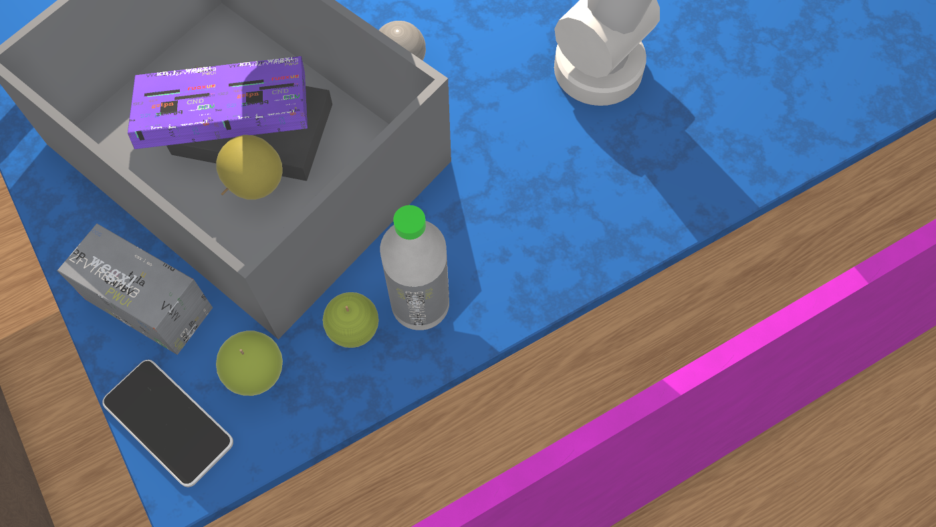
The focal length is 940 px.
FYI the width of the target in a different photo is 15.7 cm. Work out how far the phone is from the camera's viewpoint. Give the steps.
Actual span ≈ 6.9 cm
Opposite edges: (143, 446), (191, 398)
Apparent span = √((191 - 143)² + (446 - 398)²) = 68 px
Depth = focal length · actual span / apparent span = 940 · 6.9 / 68 = 95.4 cm
